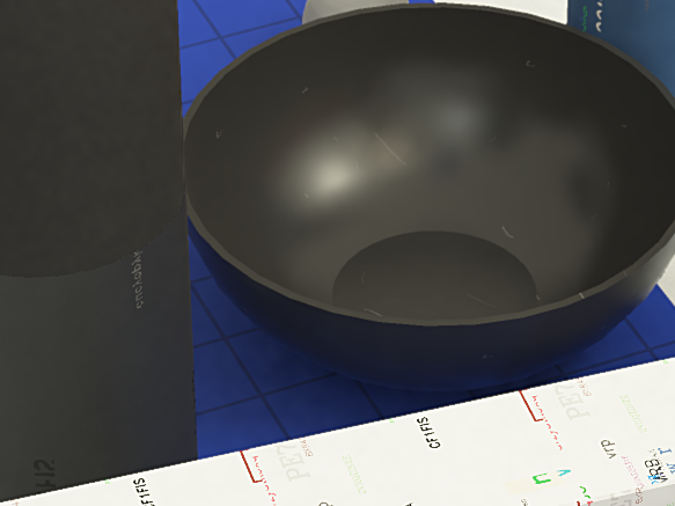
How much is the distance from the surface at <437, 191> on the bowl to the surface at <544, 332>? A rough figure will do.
0.15 metres.
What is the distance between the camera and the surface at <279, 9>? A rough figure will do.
1.5 metres.
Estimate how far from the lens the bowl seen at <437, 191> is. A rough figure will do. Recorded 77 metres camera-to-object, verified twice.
77 metres can't be right. It looks like about 1.39 metres.
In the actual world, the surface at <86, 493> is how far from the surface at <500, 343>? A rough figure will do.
0.27 metres.
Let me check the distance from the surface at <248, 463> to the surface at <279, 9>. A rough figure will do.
0.5 metres.
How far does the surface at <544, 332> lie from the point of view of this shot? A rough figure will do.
1.26 metres.
